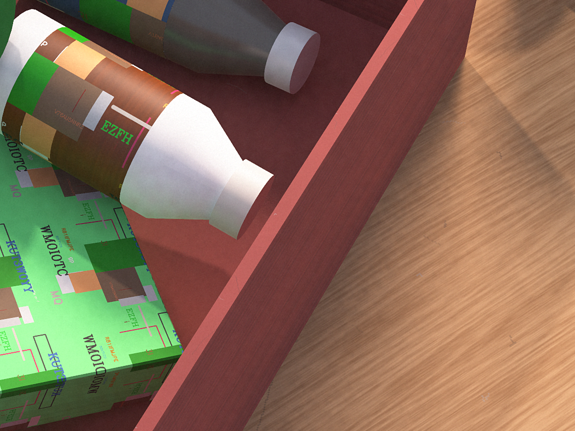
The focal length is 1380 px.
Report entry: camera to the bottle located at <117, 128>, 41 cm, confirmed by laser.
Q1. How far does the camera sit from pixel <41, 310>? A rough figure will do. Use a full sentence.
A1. The camera is separated from pixel <41, 310> by 41 cm.

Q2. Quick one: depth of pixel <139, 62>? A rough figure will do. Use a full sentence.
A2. The camera is separated from pixel <139, 62> by 50 cm.

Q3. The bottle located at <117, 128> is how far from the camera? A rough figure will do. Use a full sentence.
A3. Relative to the camera, the bottle located at <117, 128> sits at a depth of 41 cm.

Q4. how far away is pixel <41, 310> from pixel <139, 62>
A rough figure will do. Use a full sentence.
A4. The direct distance between pixel <139, 62> and pixel <41, 310> works out to 13 cm.

